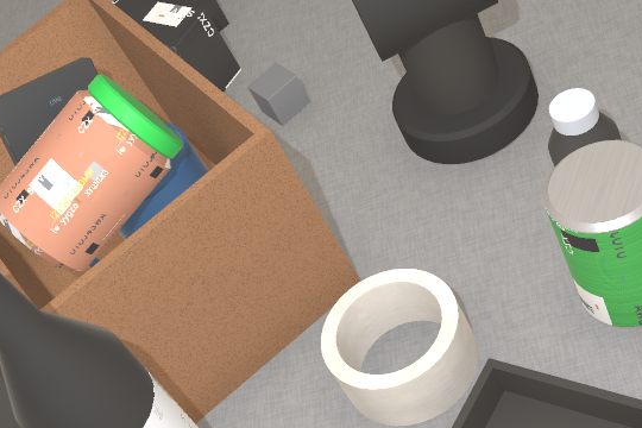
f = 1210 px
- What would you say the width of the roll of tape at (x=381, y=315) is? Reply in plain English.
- I'd put it at 95mm.
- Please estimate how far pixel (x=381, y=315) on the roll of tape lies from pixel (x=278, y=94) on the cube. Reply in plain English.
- The distance is about 268mm.
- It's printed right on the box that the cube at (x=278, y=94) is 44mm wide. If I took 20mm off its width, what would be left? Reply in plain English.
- It works out to 24mm.
